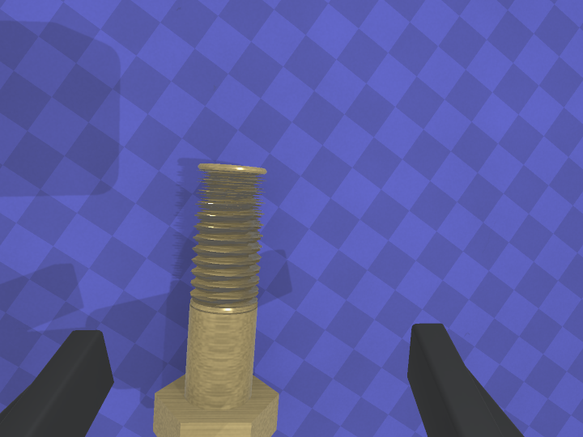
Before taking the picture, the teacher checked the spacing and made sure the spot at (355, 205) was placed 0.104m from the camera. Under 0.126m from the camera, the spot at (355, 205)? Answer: Yes.
